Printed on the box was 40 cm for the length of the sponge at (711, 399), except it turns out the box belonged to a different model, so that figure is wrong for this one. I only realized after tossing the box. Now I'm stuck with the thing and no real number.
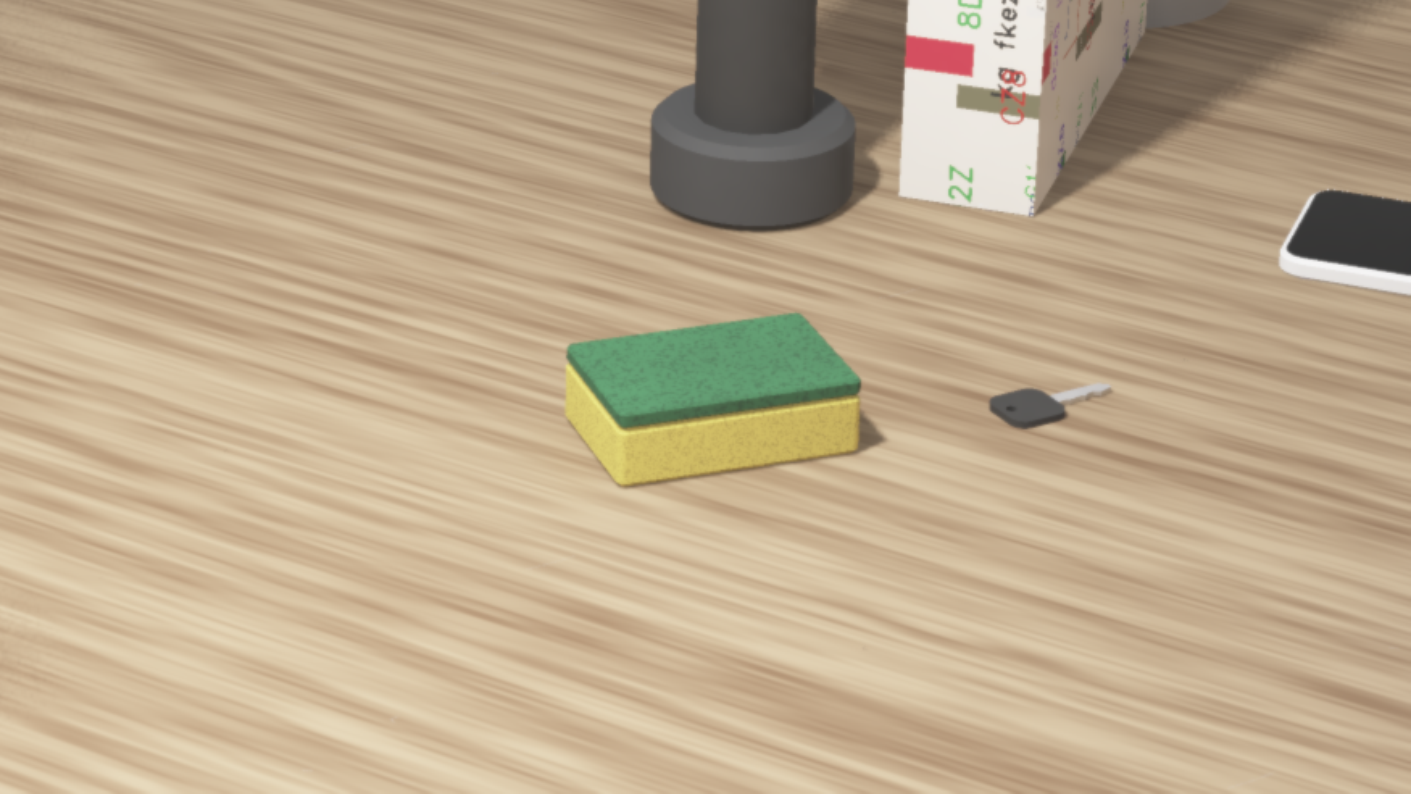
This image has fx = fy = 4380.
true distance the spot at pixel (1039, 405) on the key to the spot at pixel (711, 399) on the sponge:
13 cm
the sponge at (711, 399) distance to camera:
148 cm
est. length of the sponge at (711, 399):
10 cm
